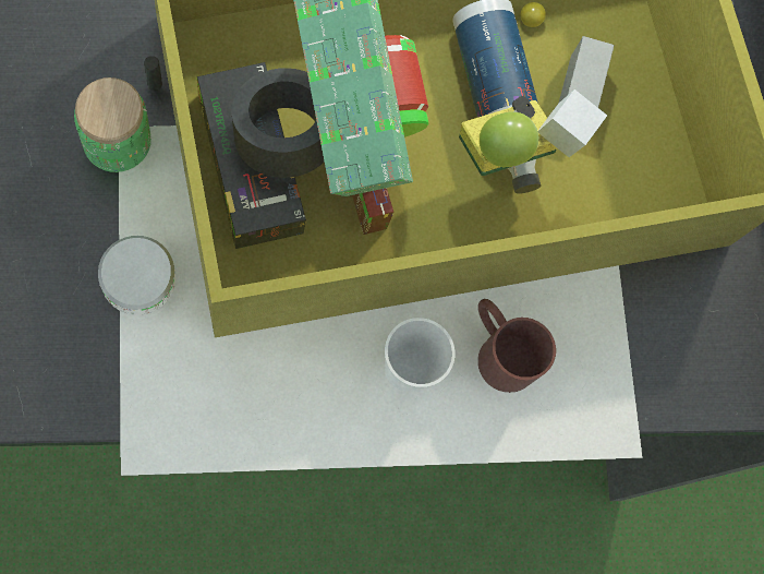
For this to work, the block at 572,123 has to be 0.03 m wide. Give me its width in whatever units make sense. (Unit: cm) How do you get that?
Depth ≈ 128.7 cm
Endpoints: (554, 109), (590, 138)
Apparent span = √((590 - 554)² + (138 - 109)²) = 46 px
Focal length ≈ 1230 px
Physical span = depth × apparent span / focal length = 128.7 × 46 / 1230 = 4.8 cm
